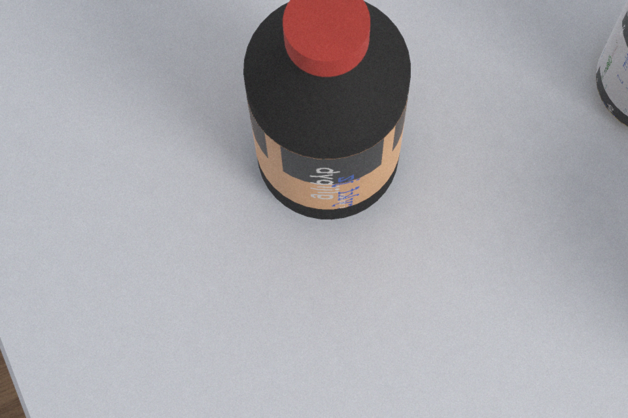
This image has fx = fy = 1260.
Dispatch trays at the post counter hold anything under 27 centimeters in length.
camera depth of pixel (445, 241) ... 54 centimeters.
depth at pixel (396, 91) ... 46 centimeters.
